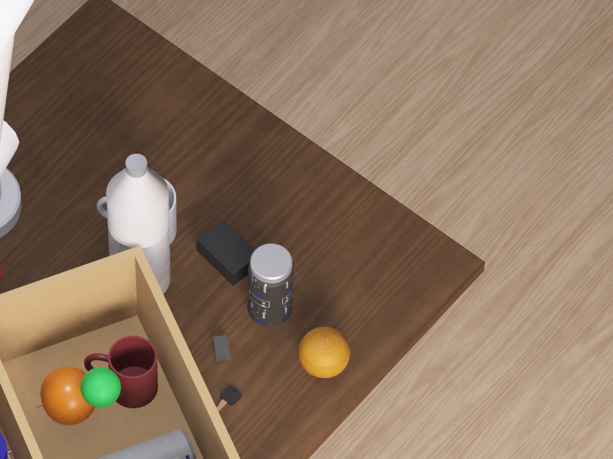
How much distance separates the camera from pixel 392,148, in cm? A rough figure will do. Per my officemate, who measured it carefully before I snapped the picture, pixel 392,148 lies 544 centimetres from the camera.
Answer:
544
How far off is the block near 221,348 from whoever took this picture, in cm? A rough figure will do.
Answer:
435
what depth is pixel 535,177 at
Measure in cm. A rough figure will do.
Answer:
542
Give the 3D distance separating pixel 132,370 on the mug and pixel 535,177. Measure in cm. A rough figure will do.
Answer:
131
